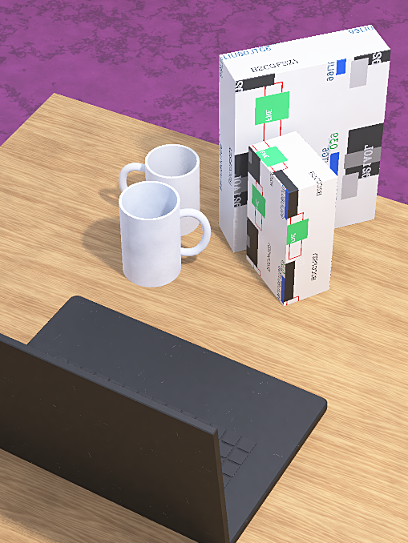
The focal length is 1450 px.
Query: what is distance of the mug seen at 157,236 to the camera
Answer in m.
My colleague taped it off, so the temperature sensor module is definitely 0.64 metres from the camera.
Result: 1.72 metres.
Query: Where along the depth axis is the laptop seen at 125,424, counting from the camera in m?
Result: 1.39 metres.
